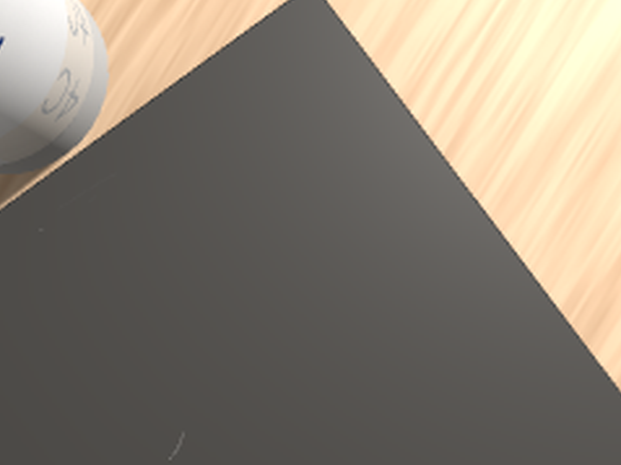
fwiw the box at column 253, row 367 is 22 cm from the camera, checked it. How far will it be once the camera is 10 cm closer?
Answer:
12 cm
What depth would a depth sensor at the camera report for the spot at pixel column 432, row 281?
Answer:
22.1 cm
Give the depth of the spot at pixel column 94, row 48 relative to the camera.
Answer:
24.6 cm
